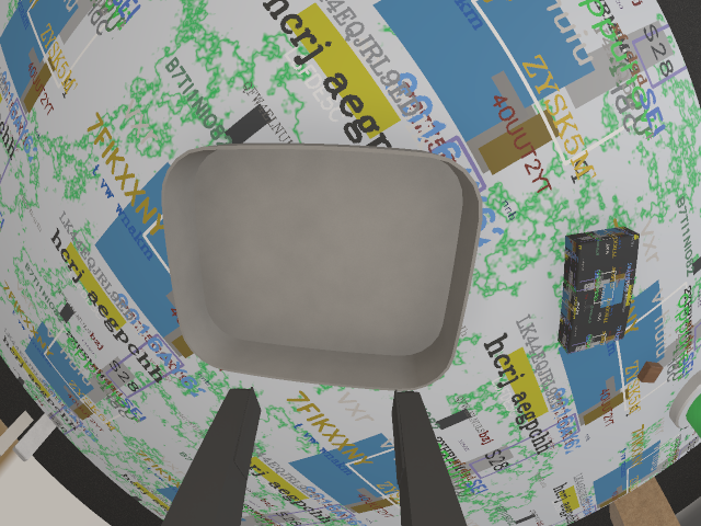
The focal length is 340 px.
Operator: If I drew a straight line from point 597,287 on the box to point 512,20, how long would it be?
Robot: 19.3 cm
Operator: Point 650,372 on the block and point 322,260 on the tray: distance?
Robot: 34 cm
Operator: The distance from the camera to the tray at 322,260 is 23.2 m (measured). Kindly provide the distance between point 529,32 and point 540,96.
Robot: 4.5 cm
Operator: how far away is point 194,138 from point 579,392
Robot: 39.6 cm
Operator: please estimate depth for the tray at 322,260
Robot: I think there's been a mix-up: it looks like 23.2 cm, not 23.2 m.
